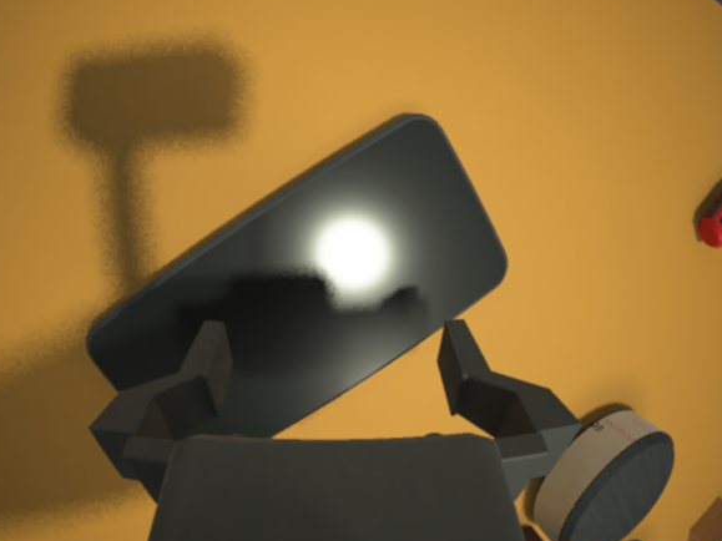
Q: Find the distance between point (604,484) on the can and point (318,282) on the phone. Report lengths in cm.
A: roughly 16.1cm
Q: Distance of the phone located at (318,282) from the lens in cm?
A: I'd estimate 13cm.
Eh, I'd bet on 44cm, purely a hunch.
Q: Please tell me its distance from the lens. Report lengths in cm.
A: Approximately 13cm.
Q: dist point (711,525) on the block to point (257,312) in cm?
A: Around 50.2cm, point to point.
